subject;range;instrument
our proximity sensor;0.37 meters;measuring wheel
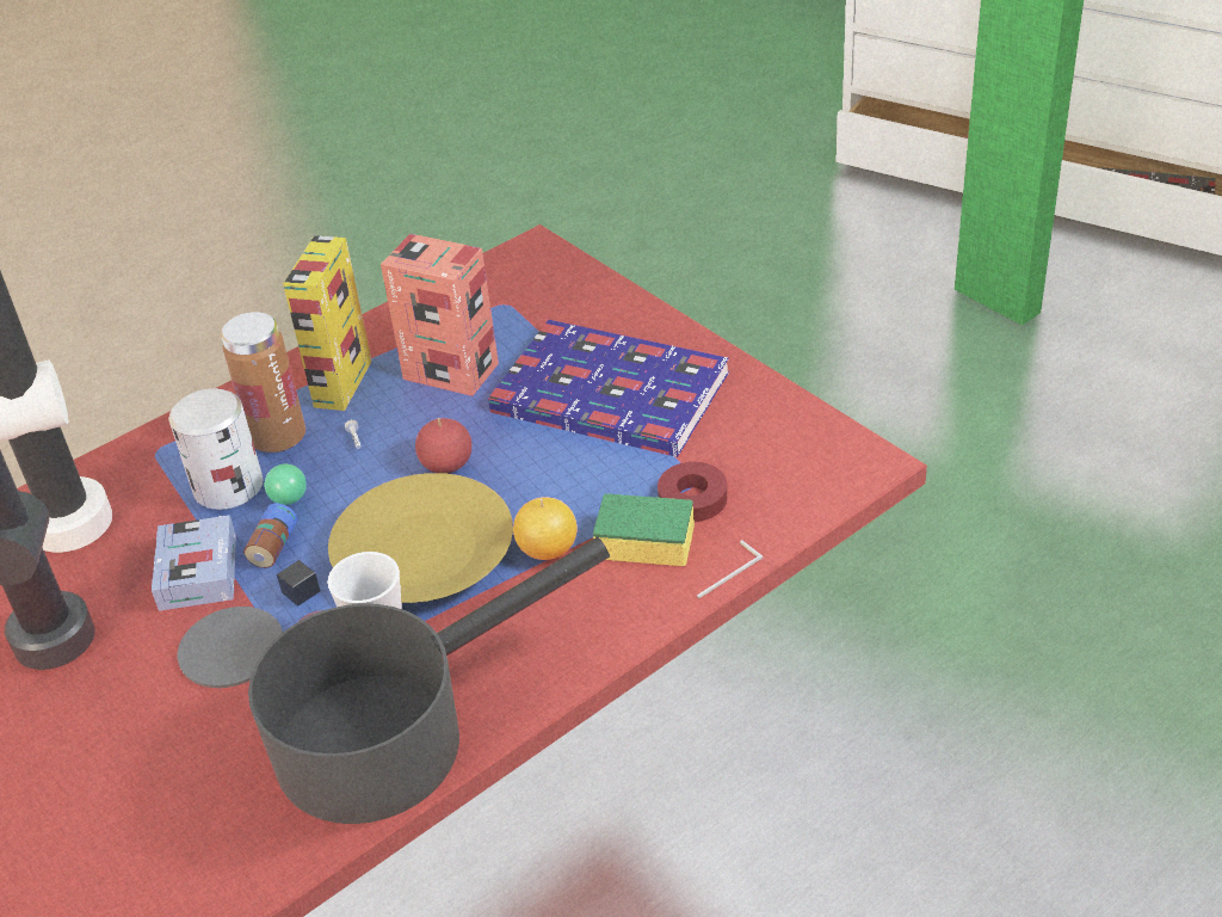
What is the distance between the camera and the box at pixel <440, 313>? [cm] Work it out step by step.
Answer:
Real span ≈ 10.8 cm
Edge pixels: (392, 322), (489, 308)
Apparent span = √((489 - 392)² + (322 - 308)²) = 98 px
Focal length ≈ 1580 px
Depth = focal length × real span / apparent span = 1580 × 10.8 / 98 = 174.1 cm
